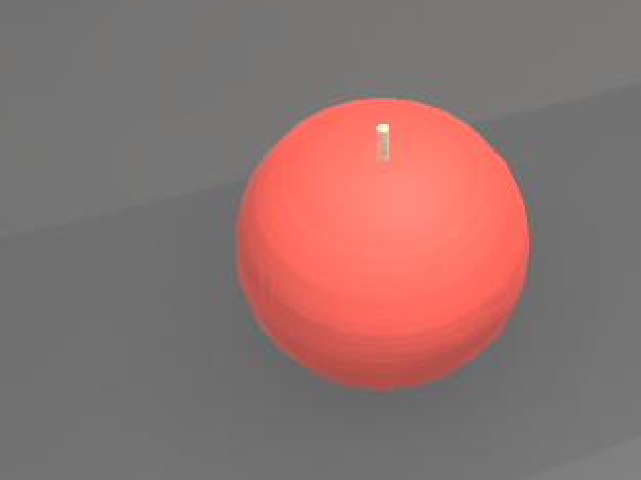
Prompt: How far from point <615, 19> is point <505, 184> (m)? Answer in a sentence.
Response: The vector from point <505, 184> to point <615, 19> has a length of 0.1 m.

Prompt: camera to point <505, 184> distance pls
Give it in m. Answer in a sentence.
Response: The distance between the lens and point <505, 184> is 1.2 m.

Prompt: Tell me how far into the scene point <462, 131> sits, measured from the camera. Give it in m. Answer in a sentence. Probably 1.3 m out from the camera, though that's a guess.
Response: Point <462, 131> has a depth from the camera of 1.2 m.

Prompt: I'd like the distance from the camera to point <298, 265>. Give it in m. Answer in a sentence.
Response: Point <298, 265> has a depth from the camera of 1.2 m.

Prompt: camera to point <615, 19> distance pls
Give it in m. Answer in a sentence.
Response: Along the camera's viewing axis, point <615, 19> is 1.3 m out.

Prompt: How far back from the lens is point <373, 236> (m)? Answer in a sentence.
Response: Point <373, 236> sits 1.2 m from the camera.

